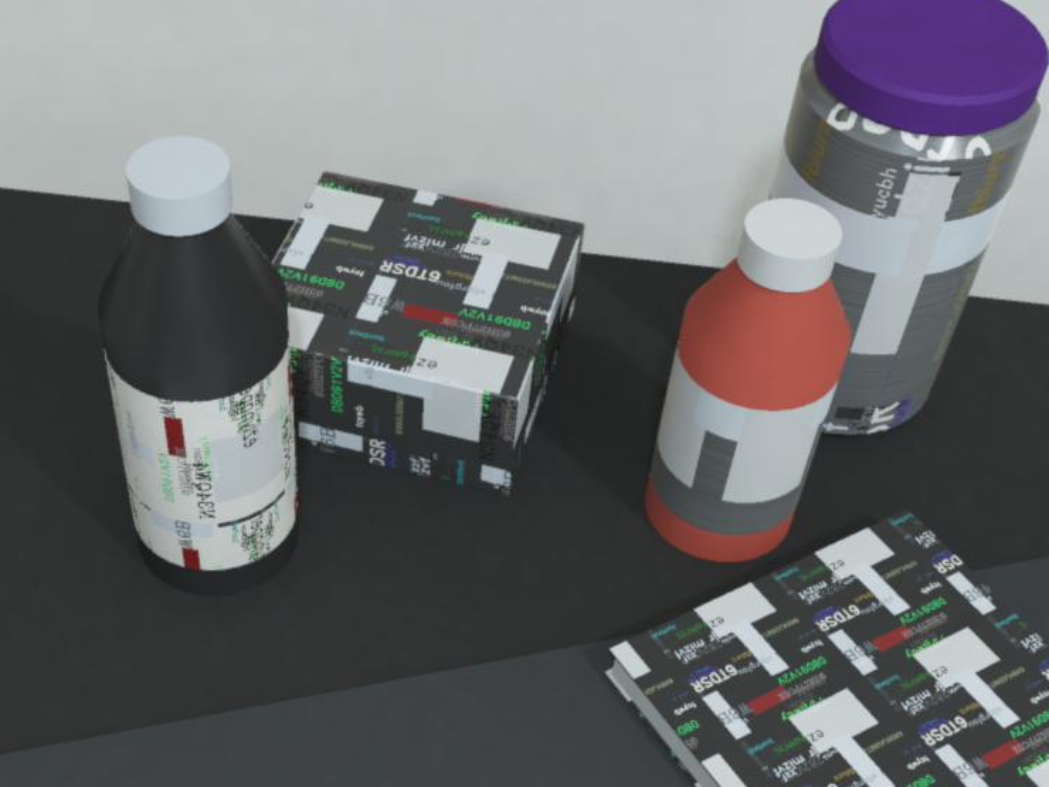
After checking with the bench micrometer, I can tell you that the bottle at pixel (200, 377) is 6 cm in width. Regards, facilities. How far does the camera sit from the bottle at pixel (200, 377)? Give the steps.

Actual size ~ 6.0 cm (your figure)
Edges: (109, 380), (289, 351)
Size in pixels = sqrt((289 - 109)**2 + (380 - 351)**2) = 182 px
Focal length ~ 1540 px
Depth = focal length * actual size / size in pixels = 1540 * 6.0 / 182 = 50.8 cm
